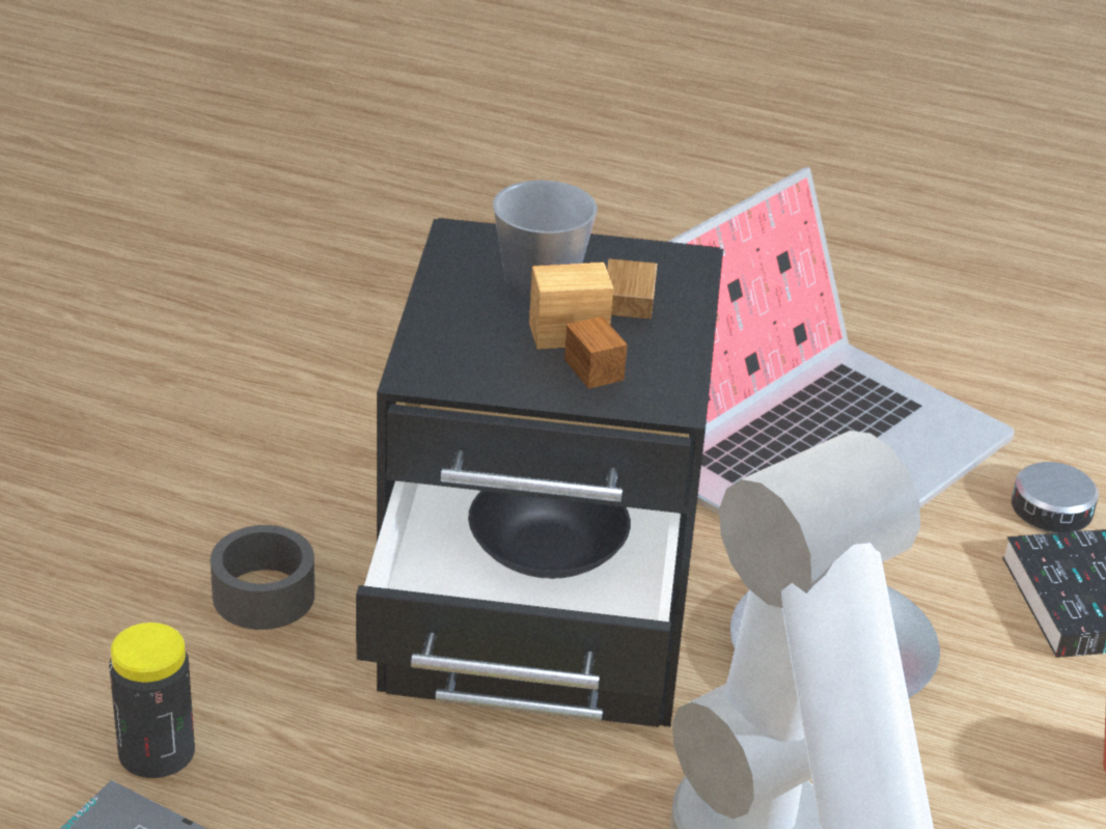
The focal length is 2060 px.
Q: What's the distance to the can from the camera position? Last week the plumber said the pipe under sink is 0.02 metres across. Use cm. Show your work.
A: Physical size ~ 8.4 cm
Edge pixels: (1013, 487), (1095, 507)
Size in the image = sqrt((1095 - 1013)**2 + (507 - 487)**2) = 84 px
Distance from the camera = focal length * physical size / size in the image = 2060 * 8.4 / 84 = 206.0 cm
